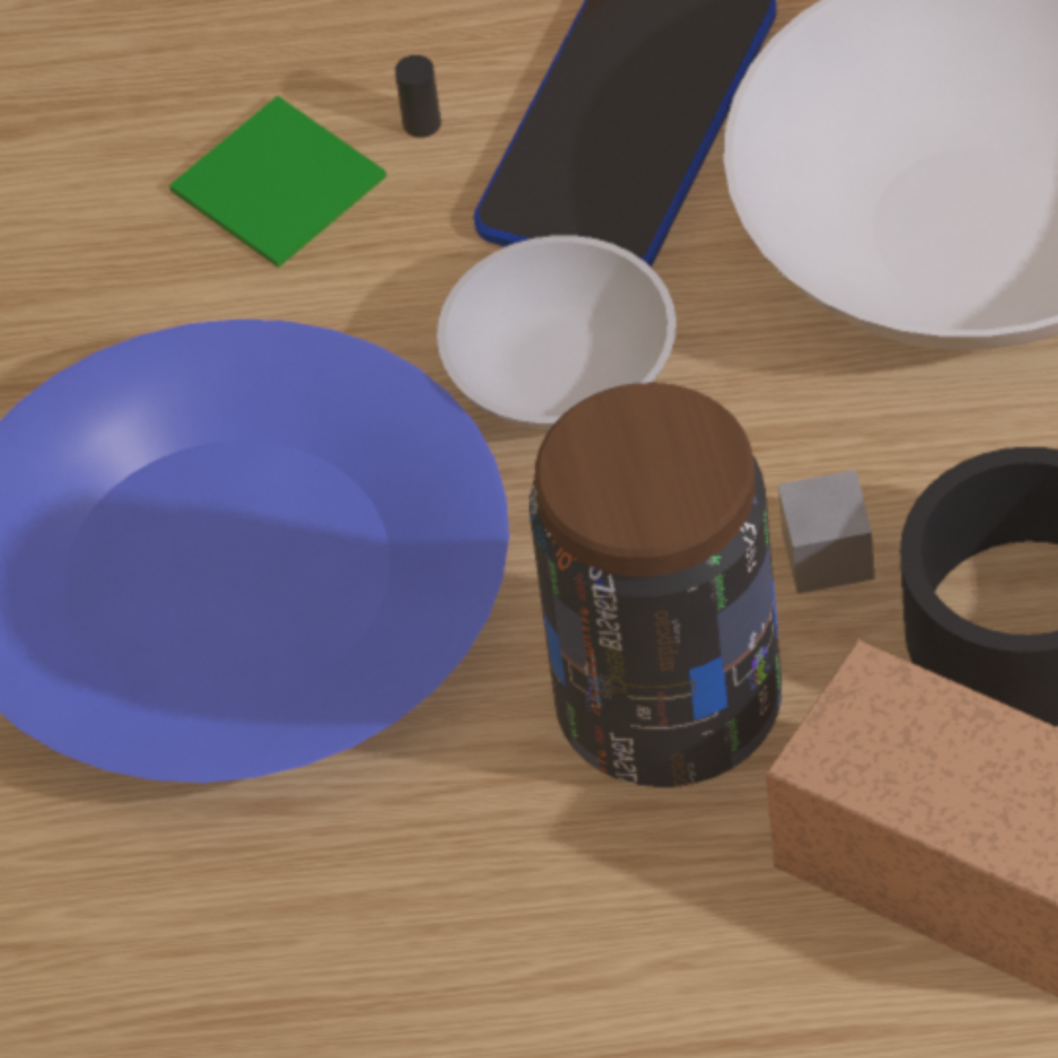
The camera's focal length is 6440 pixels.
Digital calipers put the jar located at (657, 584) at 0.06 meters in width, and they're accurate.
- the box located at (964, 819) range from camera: 1.66 meters
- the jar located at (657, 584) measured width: 0.06 meters
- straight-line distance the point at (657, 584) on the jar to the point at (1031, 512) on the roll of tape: 0.15 meters
